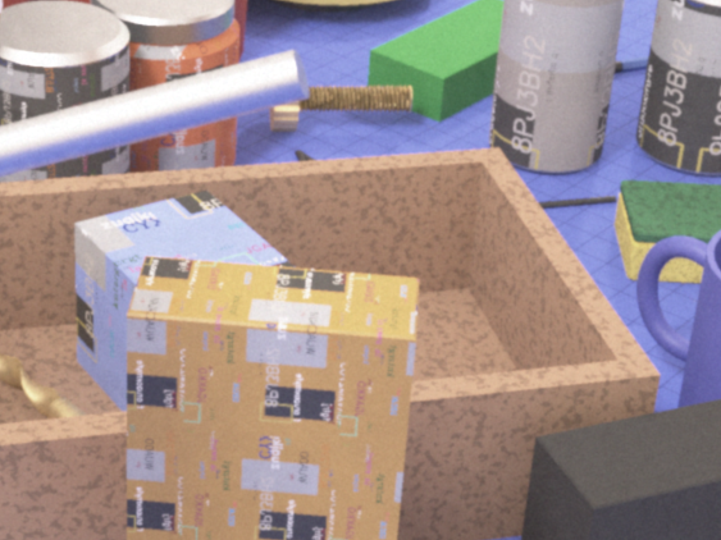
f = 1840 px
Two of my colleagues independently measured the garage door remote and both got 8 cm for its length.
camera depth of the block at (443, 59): 110 cm
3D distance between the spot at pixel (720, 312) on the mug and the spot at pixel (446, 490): 15 cm
